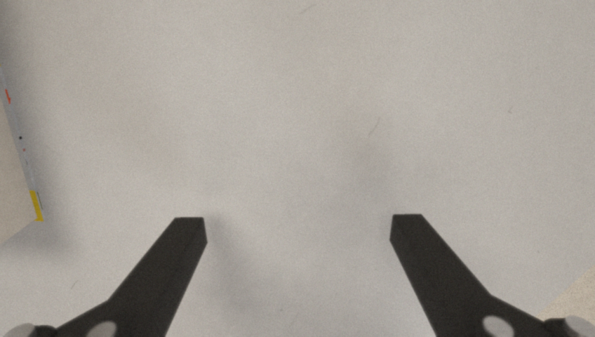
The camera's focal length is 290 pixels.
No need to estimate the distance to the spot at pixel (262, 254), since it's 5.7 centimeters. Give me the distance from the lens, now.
5.7 centimeters
